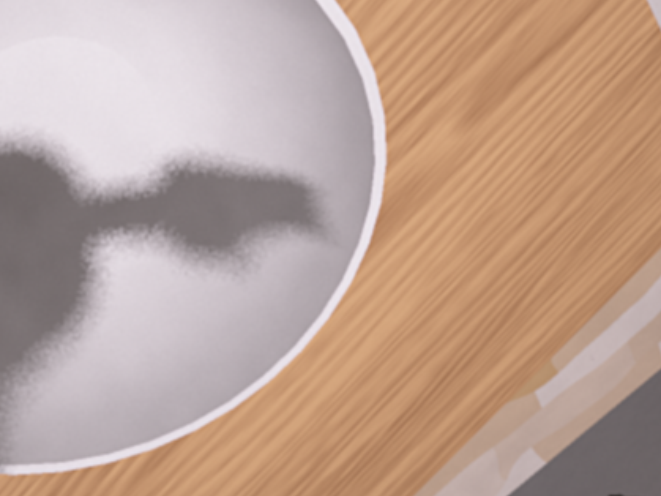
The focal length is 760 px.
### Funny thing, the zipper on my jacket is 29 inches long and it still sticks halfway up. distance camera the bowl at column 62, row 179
Approximately 8.2 inches.

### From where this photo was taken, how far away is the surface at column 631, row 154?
Approximately 13 inches.

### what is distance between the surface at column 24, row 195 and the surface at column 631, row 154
Approximately 9.7 inches.

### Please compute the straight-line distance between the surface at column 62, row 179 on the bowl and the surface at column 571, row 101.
Approximately 7.5 inches.

